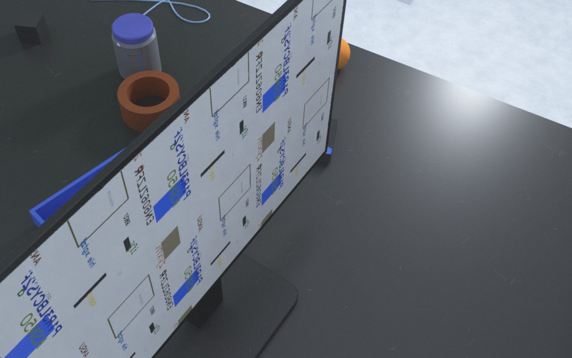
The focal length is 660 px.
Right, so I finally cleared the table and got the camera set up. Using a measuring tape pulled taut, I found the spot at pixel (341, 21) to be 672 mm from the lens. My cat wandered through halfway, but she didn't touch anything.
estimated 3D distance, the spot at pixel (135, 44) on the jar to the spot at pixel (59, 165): 205 mm
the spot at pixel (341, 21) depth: 672 mm
